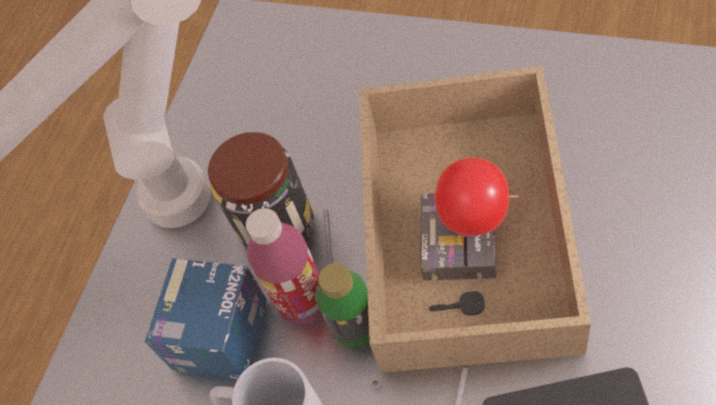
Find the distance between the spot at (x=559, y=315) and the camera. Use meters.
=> 0.863
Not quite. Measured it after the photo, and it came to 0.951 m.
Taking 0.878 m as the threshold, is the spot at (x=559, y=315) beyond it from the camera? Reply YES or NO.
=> YES
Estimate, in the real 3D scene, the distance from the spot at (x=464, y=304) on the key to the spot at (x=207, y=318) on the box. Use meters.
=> 0.284
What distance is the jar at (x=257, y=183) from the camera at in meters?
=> 0.936
